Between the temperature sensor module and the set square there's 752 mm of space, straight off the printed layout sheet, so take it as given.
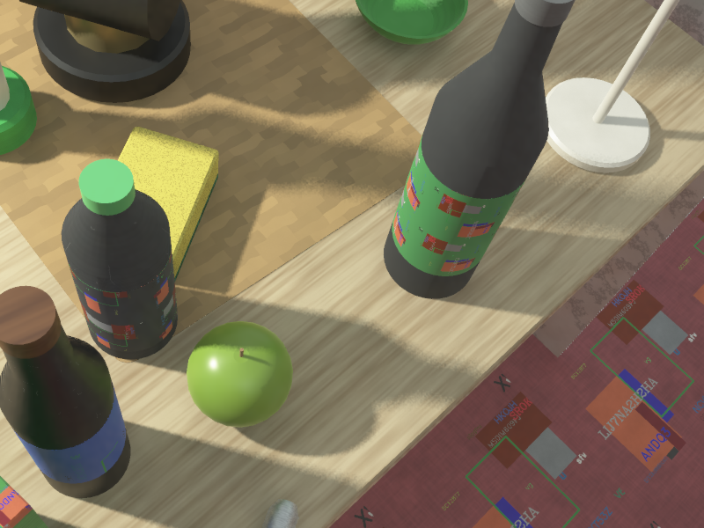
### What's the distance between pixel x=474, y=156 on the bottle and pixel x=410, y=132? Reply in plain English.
Somewhere around 247 mm.

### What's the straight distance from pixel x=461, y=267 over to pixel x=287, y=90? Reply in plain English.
It comes to 244 mm.

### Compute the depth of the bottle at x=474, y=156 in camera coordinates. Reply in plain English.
Roughly 534 mm from the viewpoint.

